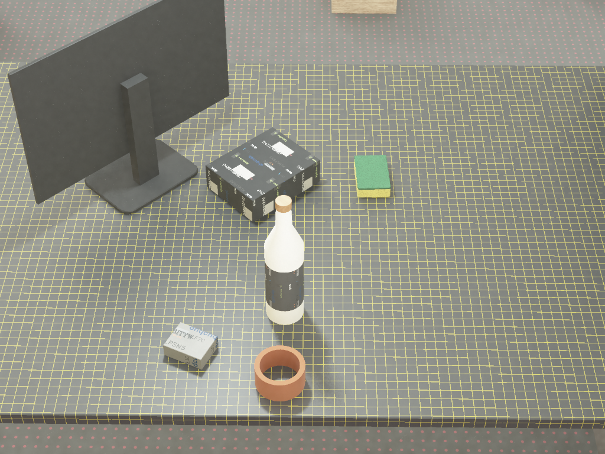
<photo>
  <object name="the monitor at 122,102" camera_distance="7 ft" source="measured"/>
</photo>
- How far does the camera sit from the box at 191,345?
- approximately 6.3 ft
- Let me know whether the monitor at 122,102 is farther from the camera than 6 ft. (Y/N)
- Y
